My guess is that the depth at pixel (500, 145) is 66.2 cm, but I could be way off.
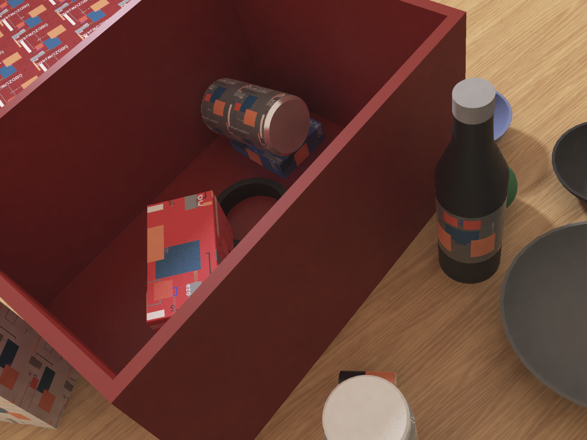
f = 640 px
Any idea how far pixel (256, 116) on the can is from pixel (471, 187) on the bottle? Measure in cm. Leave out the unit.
25.6
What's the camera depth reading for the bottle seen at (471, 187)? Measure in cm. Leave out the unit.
50.8
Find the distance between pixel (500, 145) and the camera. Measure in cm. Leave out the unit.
71.2
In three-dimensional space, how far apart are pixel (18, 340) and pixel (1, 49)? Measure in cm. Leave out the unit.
191.1
